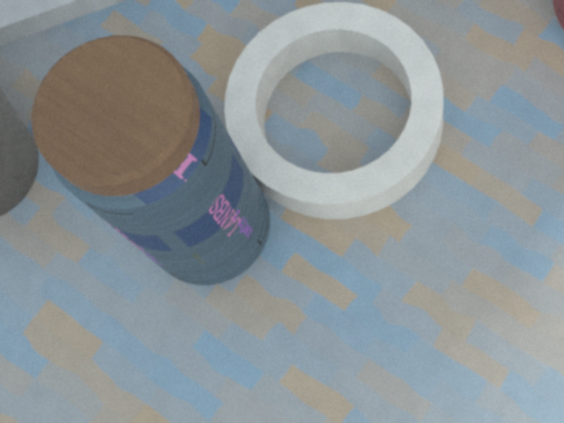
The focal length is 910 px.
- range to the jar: 0.302 m.
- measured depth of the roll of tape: 0.458 m.
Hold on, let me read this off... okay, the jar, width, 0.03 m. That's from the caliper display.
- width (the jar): 0.03 m.
